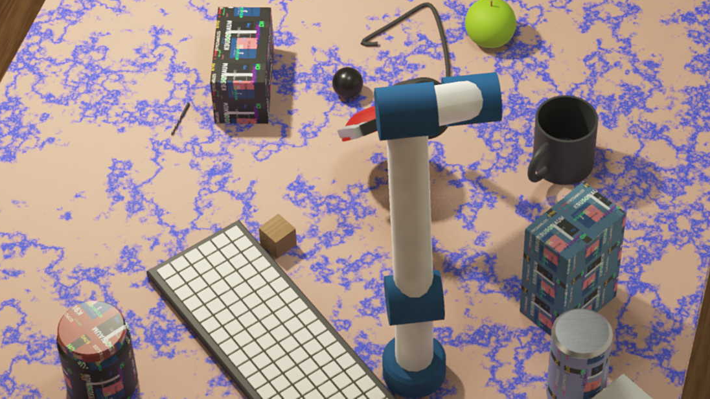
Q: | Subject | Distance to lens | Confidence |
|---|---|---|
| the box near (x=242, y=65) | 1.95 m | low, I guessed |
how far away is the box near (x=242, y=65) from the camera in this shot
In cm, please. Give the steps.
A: Real size ≈ 14.9 cm
Edges: (237, 123), (246, 7)
Size in the image = √((246 − 237)² + (123 − 7)²) = 116 px
Focal length ≈ 2040 px
Distance = focal length × real size / size in the image = 2040 × 14.9 / 116 = 262.0 cm
